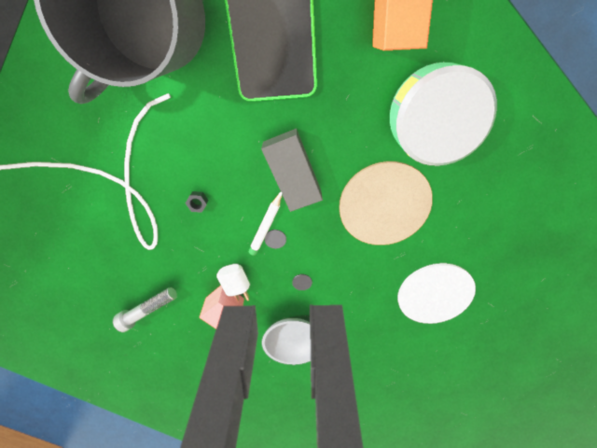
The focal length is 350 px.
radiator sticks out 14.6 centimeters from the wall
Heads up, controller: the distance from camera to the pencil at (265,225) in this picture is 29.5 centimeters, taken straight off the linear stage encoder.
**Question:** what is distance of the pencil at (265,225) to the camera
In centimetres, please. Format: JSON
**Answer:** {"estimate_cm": 29.5}

